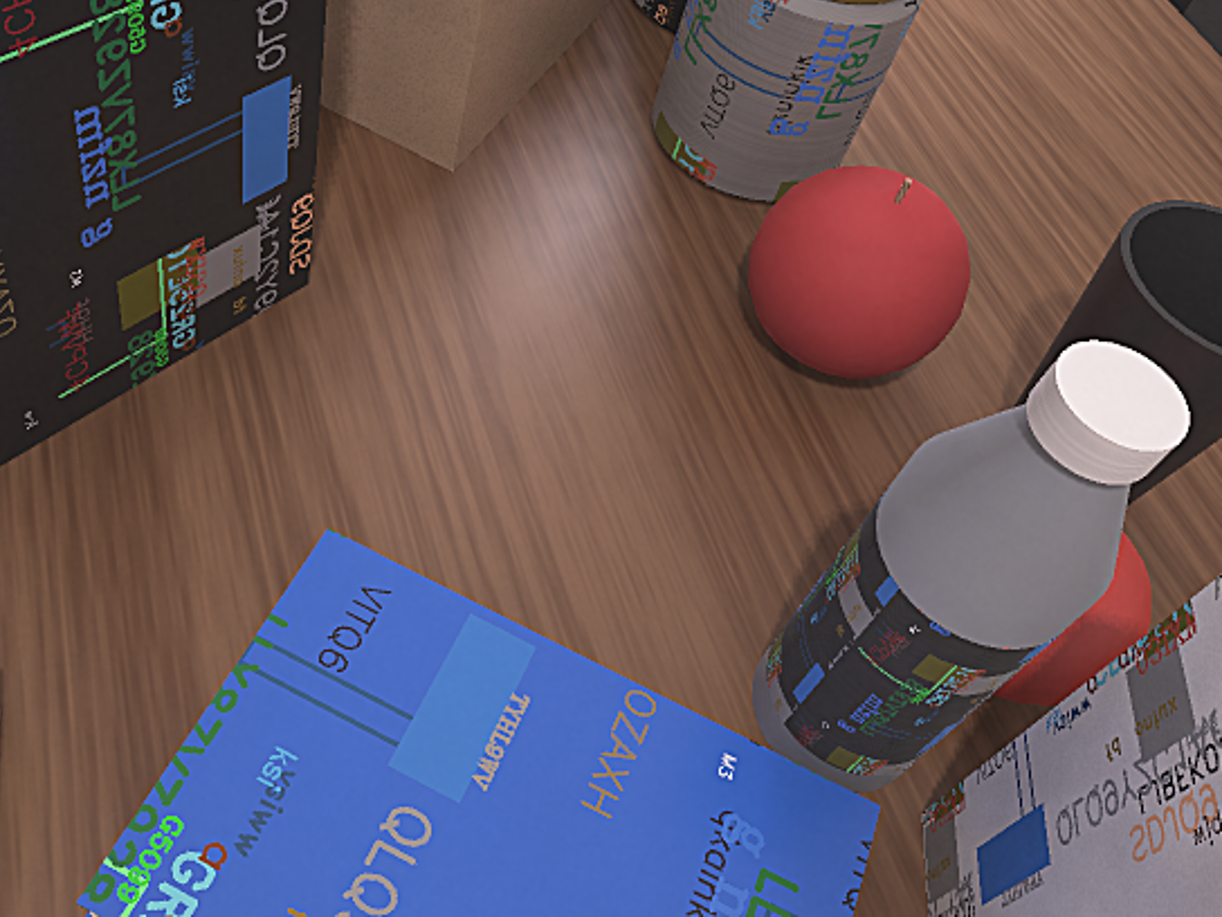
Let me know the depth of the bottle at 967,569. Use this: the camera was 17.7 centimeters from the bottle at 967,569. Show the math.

Distance ≈ 17.7 cm (given)
So the depth is 17.7 cm.
